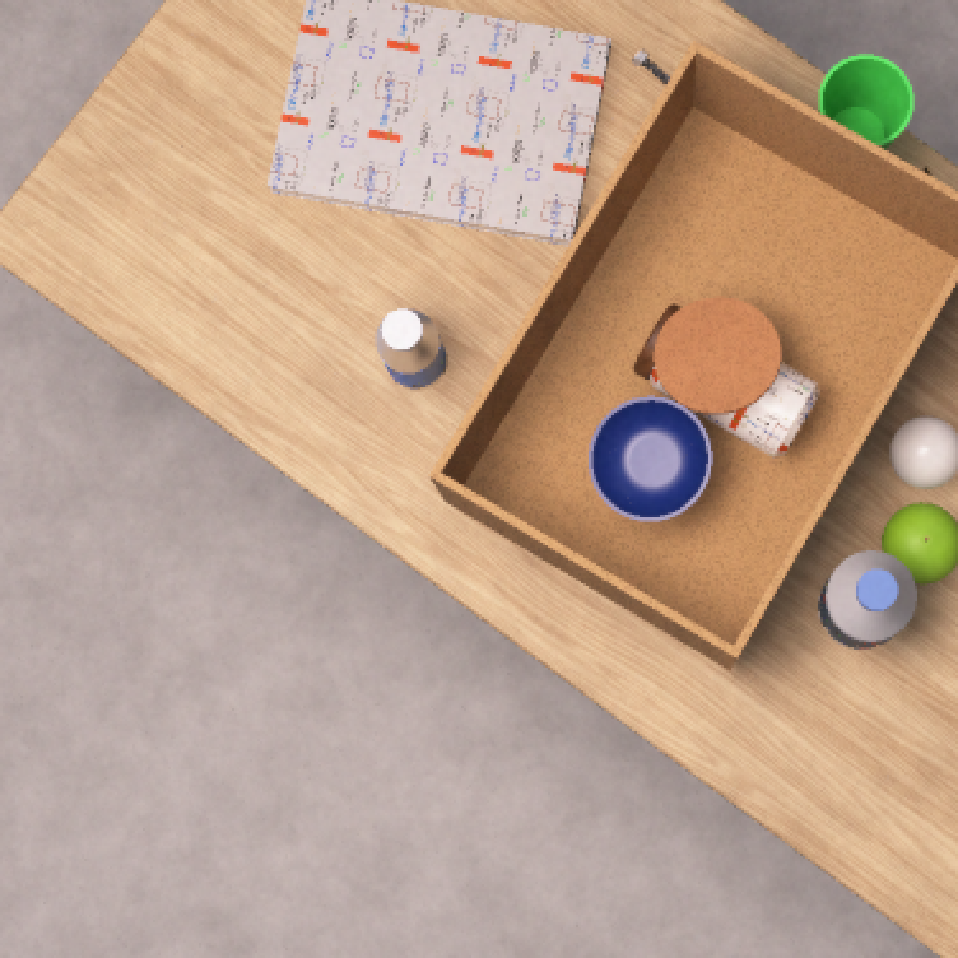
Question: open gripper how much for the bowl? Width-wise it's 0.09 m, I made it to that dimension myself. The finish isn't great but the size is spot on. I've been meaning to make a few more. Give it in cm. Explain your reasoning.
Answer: Real size ≈ 9.0 cm, as given
Answer: 9.0 cm
